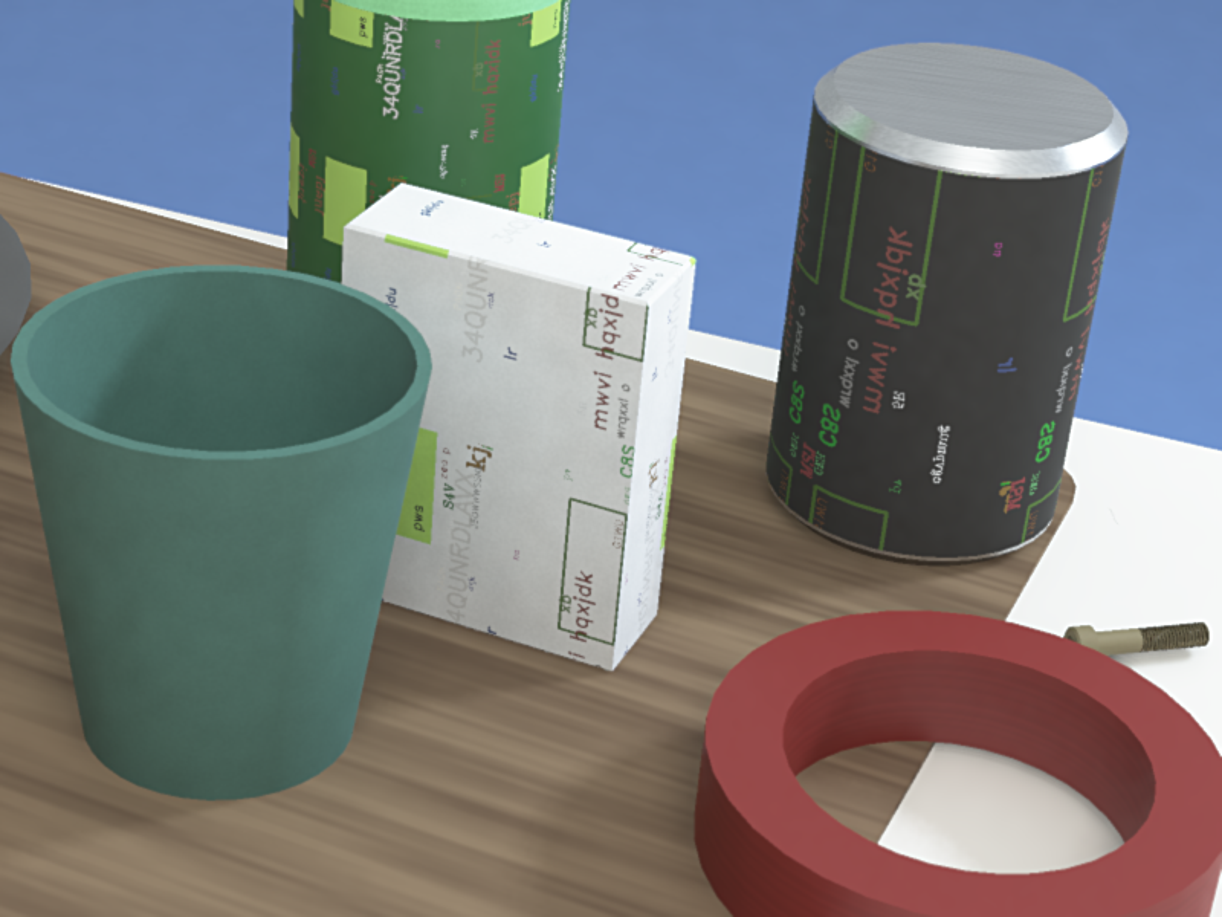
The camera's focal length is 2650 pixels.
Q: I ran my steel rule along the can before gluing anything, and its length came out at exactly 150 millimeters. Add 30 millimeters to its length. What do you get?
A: 180 millimeters
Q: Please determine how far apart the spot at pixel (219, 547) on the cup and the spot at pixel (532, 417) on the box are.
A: about 113 millimeters
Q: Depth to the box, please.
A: about 682 millimeters
